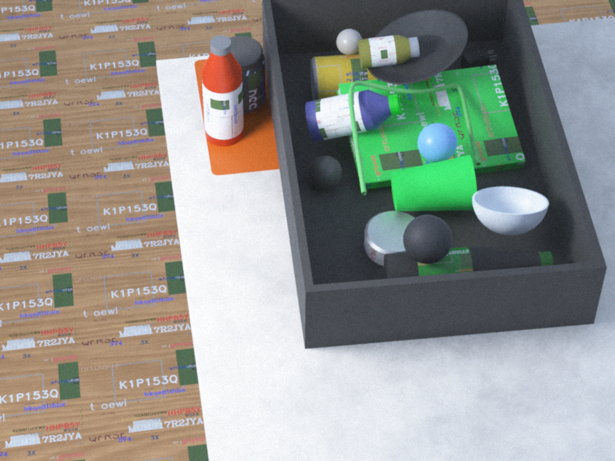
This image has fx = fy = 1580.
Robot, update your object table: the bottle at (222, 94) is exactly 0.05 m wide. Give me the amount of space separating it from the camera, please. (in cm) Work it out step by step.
Physical span = 5.0 cm, as given
Opposite edges: (203, 91), (242, 90)
Span in the image = sqrt((242 - 203)^2 + (91 - 90)^2) = 39 px
Depth = focal length * physical span / span in the image = 1580 * 5.0 / 39 = 202.6 cm
